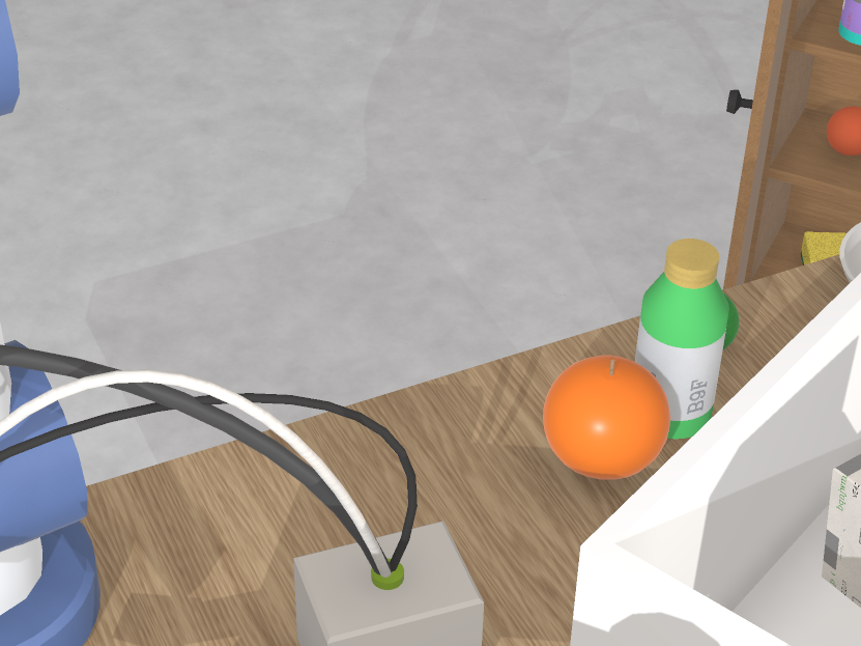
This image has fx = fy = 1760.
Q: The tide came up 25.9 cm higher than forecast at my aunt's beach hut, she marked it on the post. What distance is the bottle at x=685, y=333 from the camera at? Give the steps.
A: Actual span ≈ 10.7 cm
Edge pixels: (669, 411), (696, 238)
Span in pixels = √((696 - 669)² + (411 - 238)²) = 175 px
Distance = focal length × actual span / span in pixels = 1760 × 10.7 / 175 = 107.6 cm
